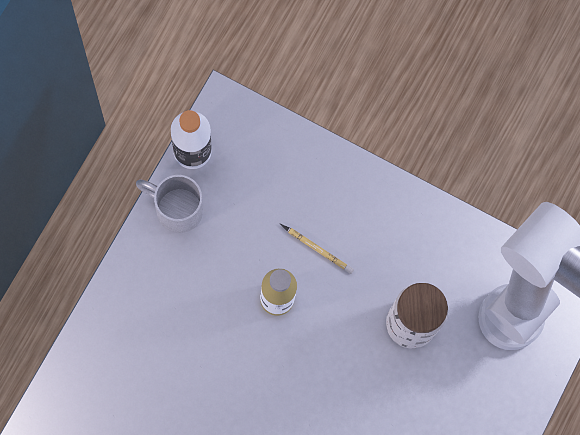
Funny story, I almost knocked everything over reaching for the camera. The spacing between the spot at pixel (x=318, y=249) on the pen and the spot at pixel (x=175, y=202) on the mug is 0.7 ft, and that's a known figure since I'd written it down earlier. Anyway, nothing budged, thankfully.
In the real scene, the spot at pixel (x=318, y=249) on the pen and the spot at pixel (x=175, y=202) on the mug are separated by 0.7 ft, point to point.
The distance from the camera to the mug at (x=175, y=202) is 6.9 ft.
